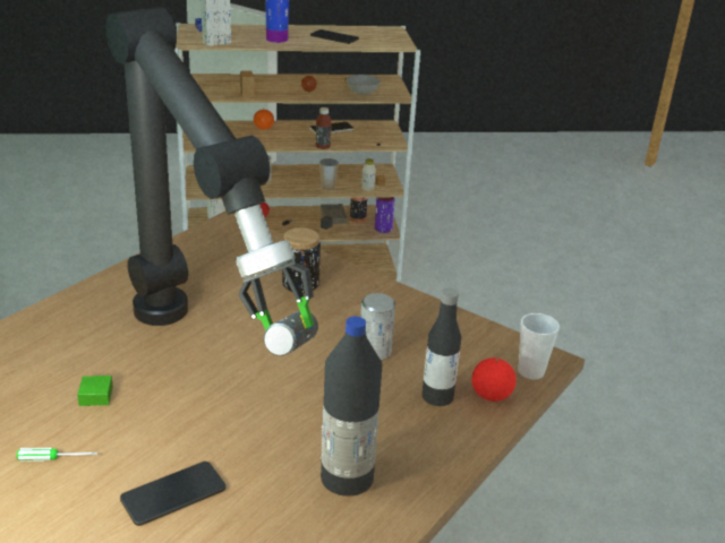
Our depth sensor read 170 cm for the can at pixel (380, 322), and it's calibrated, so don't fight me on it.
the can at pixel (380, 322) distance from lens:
170 cm
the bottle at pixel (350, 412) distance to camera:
134 cm
